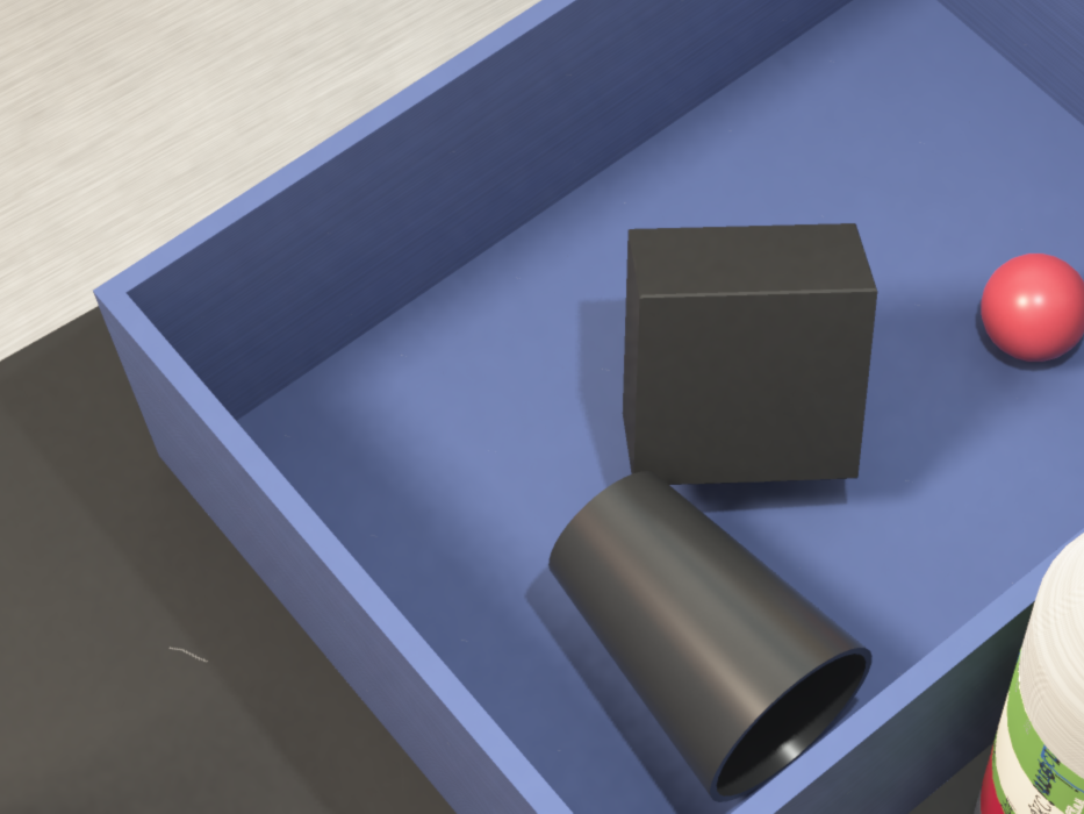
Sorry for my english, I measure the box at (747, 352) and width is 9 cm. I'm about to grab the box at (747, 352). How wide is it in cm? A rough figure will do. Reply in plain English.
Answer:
You said it's 9 cm.
